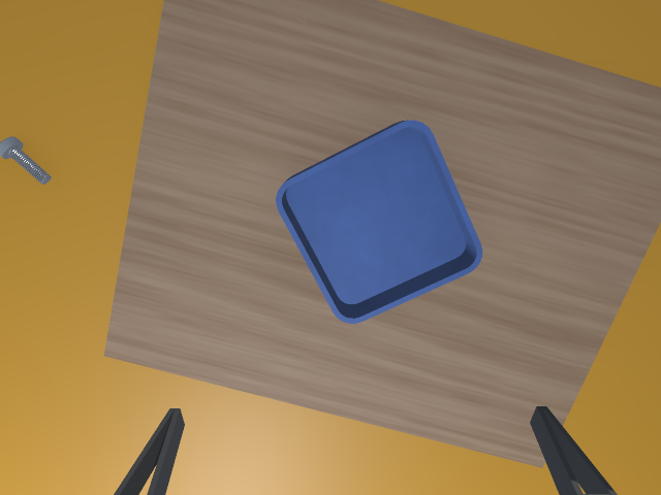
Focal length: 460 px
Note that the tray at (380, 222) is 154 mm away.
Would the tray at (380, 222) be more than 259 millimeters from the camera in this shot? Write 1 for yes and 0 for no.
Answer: 0
